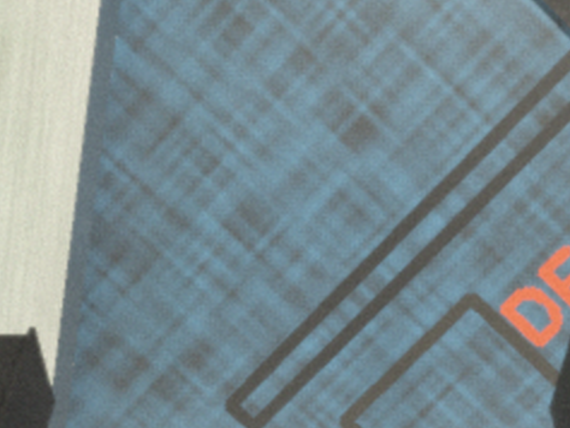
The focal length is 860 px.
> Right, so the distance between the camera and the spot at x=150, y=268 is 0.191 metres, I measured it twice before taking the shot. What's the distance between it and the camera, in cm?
19.1 centimetres.
